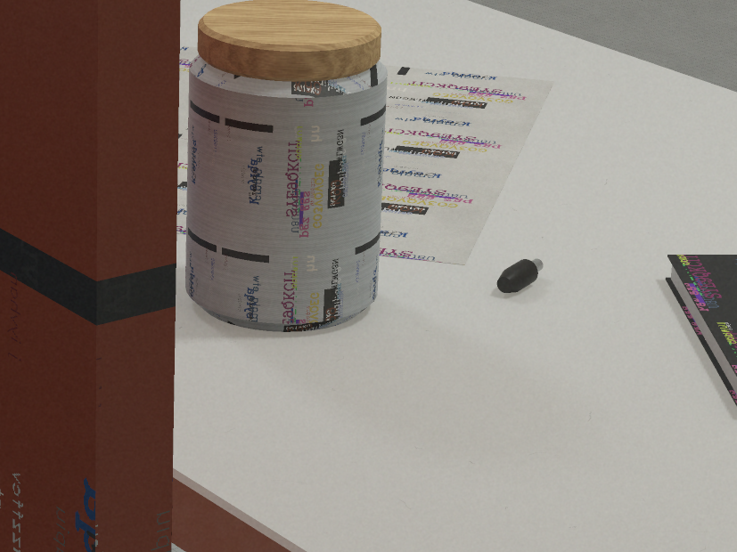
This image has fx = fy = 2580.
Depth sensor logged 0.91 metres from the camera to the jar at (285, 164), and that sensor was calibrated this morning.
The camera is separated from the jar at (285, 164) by 0.91 metres.
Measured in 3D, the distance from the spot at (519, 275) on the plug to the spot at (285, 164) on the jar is 0.12 metres.
